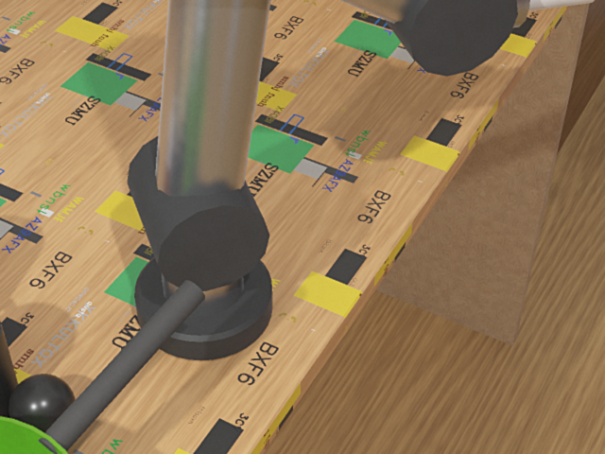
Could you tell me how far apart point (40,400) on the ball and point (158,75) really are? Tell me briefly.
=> Somewhere around 52 cm.
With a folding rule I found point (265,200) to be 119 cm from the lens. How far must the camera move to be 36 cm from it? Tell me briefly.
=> Going by the figure you gave, it's 83 cm.
